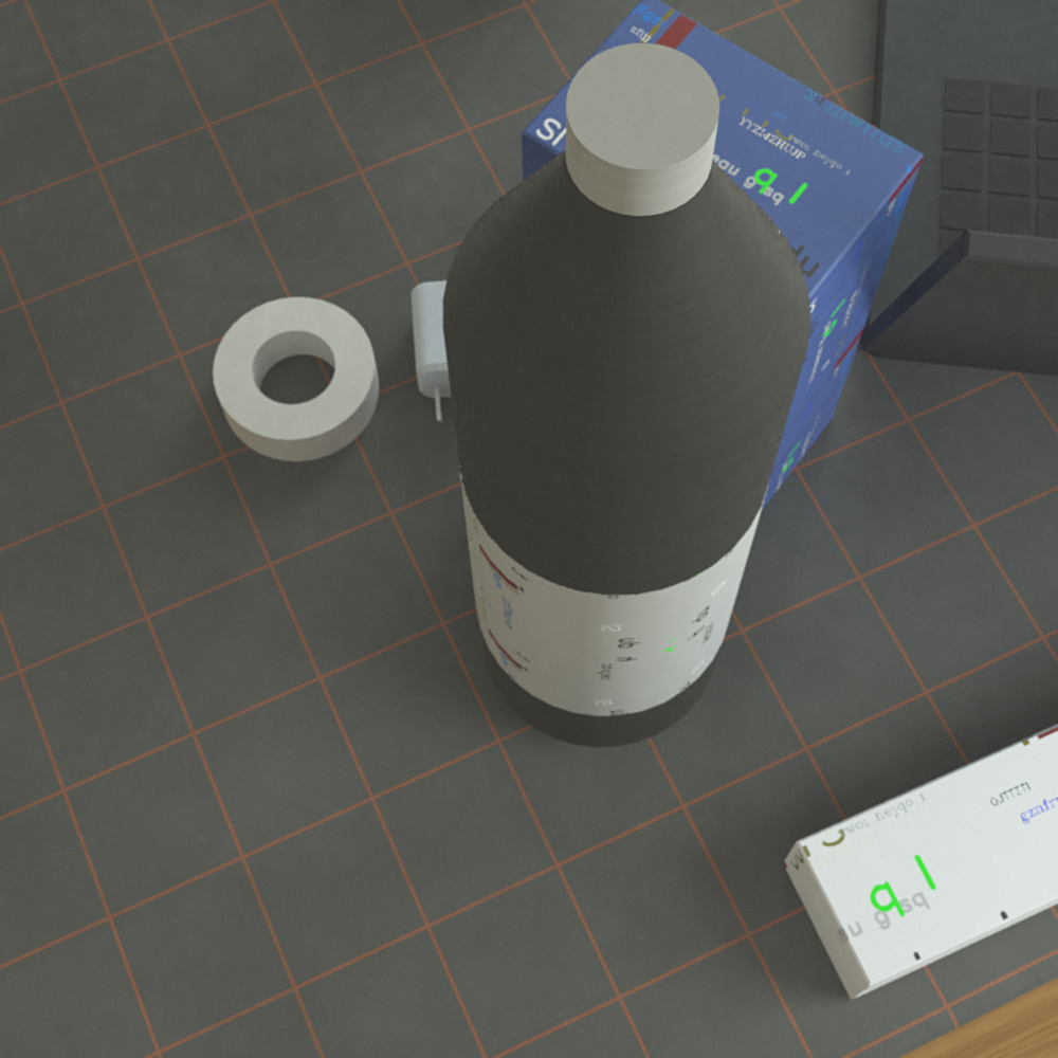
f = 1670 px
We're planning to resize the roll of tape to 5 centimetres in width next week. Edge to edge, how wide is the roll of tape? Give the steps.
Depth ≈ 63.3 cm
Opposite edges: (221, 404), (373, 353)
Apparent size = √((373 − 221)² + (404 − 353)²) = 160 px
Actual size = depth × apparent size ÷ focal length = 63.3 × 160 ÷ 1670 = 6.1 cm
